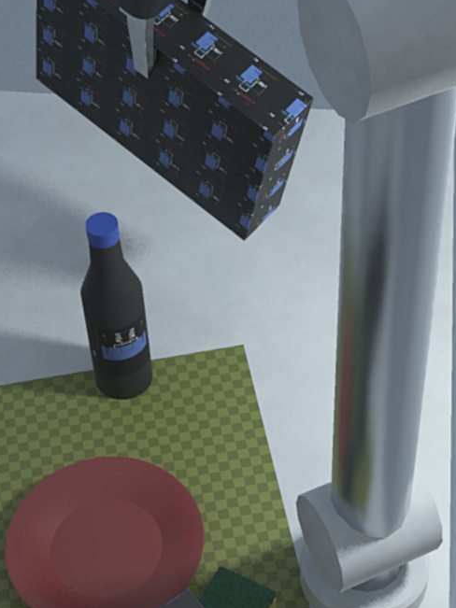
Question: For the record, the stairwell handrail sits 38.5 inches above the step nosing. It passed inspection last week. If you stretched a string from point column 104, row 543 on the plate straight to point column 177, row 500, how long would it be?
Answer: 3.1 inches

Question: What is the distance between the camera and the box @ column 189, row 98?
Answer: 48.2 inches

